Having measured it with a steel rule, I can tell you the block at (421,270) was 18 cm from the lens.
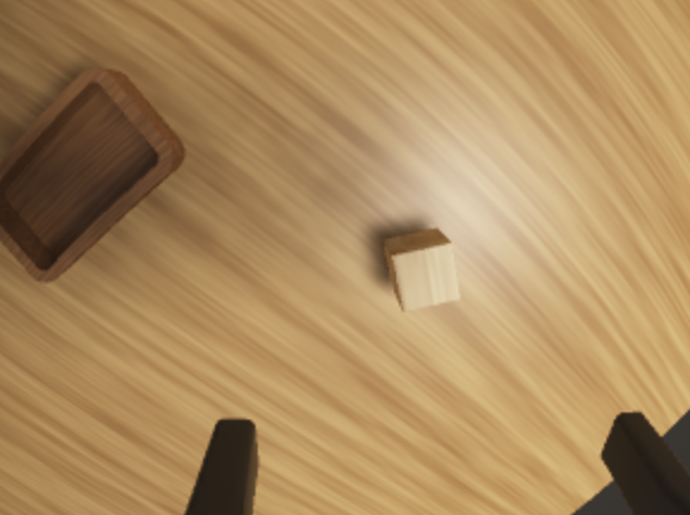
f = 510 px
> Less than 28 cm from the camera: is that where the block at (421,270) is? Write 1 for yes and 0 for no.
1
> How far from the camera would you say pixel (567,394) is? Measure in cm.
23 cm from the camera.
